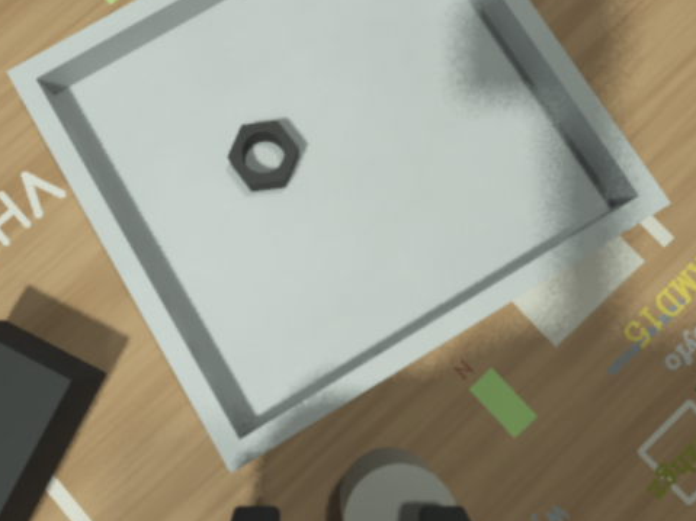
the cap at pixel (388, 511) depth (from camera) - 0.141 m
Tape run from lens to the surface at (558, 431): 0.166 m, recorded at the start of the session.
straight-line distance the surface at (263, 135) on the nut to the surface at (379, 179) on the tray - 0.033 m
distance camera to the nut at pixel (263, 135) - 0.162 m
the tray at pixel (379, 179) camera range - 0.168 m
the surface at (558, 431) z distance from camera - 0.166 m
